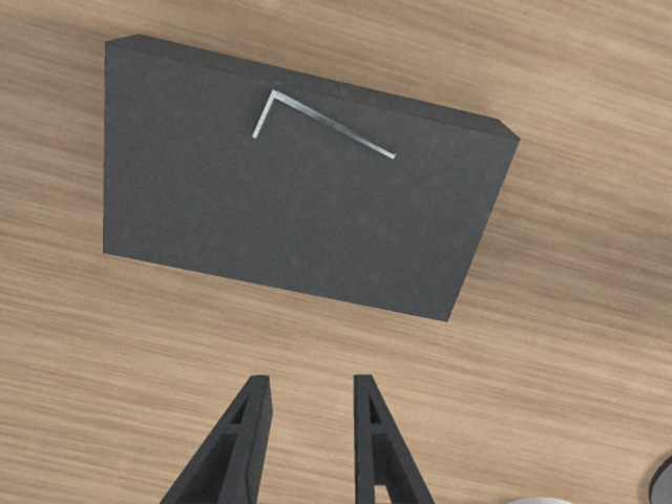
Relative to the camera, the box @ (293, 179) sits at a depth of 206 mm.
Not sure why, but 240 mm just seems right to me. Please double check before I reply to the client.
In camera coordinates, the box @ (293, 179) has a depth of 206 mm.
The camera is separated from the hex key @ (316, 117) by 191 mm.
